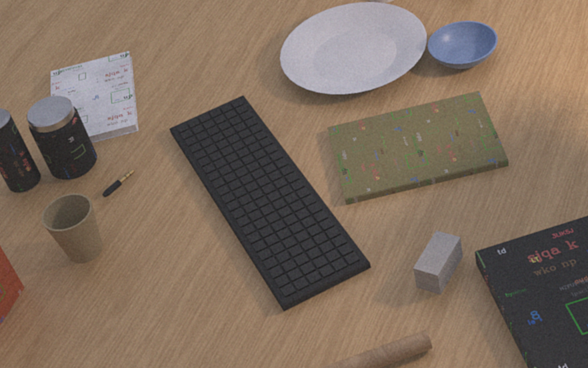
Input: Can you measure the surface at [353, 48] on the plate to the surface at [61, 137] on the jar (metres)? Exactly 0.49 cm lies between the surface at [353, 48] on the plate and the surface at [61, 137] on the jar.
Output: Roughly 0.49 metres. The 0.49 cm figure must have the wrong number or unit.
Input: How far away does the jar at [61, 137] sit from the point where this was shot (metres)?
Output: about 1.59 metres
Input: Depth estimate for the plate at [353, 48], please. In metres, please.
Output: about 1.75 metres
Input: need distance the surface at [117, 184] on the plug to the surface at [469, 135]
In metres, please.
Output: about 0.53 metres
